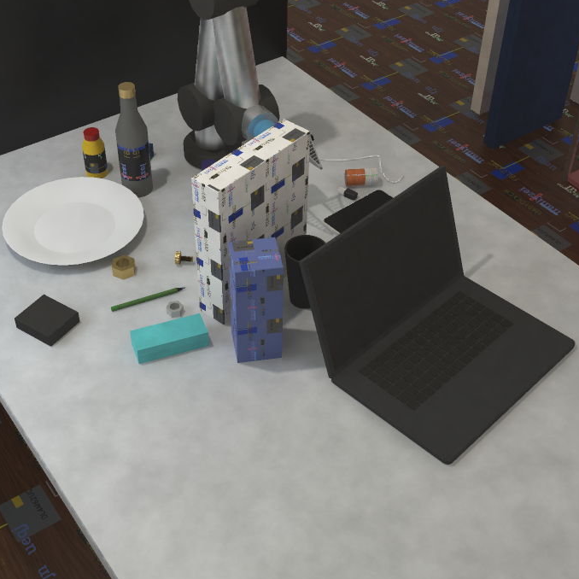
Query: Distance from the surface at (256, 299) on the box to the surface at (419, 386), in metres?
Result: 0.29 m.
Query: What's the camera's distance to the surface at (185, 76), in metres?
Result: 2.11 m.
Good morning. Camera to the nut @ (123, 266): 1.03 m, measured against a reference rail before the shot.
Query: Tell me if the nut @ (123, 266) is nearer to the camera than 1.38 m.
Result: Yes.
